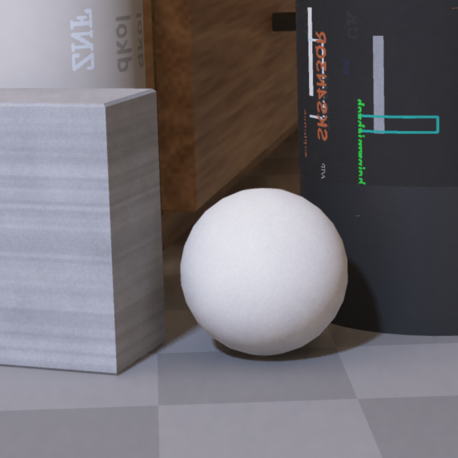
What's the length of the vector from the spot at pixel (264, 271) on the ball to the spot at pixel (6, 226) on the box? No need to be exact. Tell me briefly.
7 centimeters or so.
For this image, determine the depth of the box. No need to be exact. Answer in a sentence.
It's about 43 centimeters away.
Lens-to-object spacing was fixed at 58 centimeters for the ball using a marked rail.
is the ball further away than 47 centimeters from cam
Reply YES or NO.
YES
